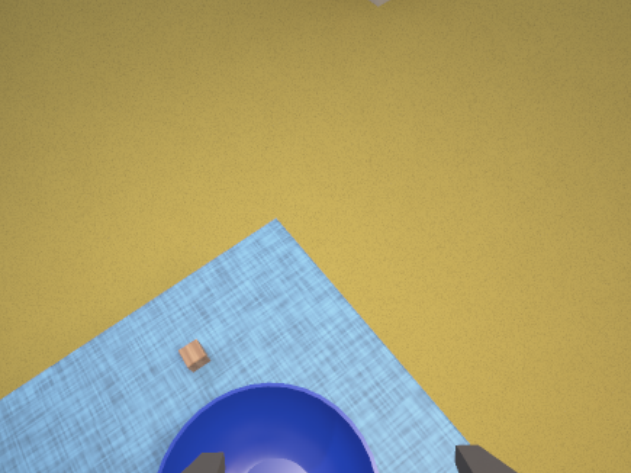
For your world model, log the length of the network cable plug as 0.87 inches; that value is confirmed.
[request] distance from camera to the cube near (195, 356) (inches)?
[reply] Around 17.4 inches.
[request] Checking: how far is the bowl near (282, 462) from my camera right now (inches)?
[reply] I'd estimate 16 inches.
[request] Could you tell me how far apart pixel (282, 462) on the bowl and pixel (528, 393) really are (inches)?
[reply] About 40.7 inches, straight-line.
